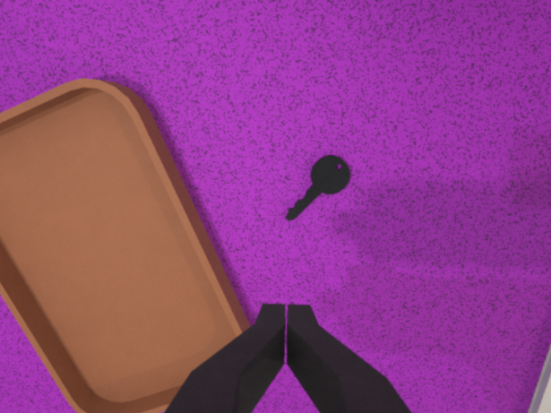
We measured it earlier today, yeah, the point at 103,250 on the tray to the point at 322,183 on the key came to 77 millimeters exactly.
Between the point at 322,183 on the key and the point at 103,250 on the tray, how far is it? 77 millimeters
